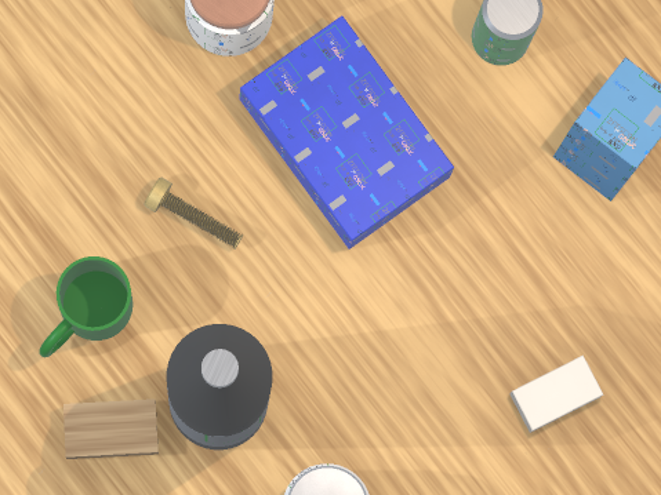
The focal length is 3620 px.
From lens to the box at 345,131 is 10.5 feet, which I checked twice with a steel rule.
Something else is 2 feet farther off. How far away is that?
12.5 feet.
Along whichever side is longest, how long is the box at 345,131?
About 0.6 feet.
